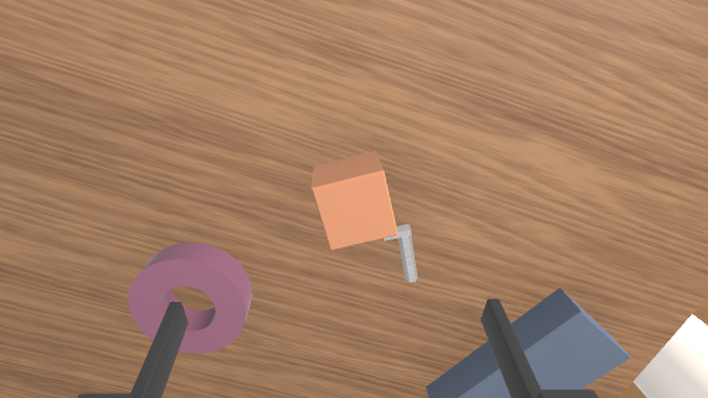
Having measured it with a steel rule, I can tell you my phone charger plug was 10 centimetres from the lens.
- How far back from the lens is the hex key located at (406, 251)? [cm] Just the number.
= 22.2
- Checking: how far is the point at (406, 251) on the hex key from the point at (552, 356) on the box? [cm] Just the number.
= 10.9
